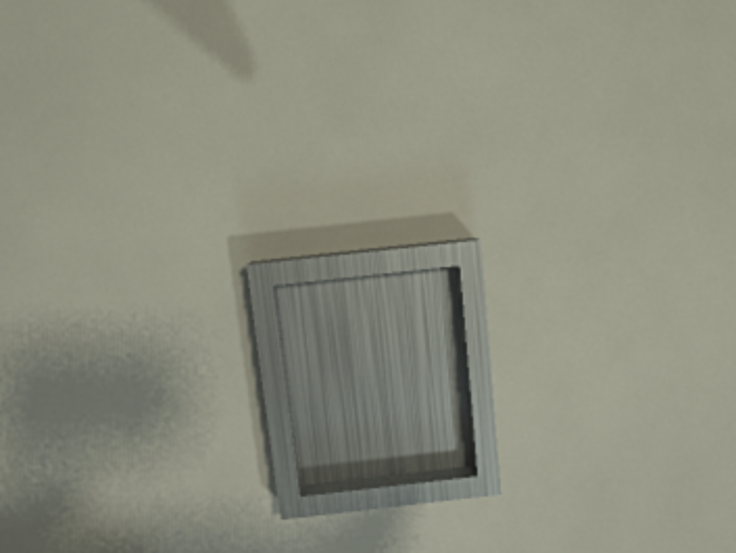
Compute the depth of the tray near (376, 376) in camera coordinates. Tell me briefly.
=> Somewhere near 25 cm.
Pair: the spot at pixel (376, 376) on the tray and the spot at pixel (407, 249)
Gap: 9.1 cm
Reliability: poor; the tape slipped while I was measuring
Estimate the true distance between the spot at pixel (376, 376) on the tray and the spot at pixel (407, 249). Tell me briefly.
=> I'd say 4.8 cm.
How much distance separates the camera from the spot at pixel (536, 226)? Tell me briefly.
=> Somewhere near 24.8 cm.
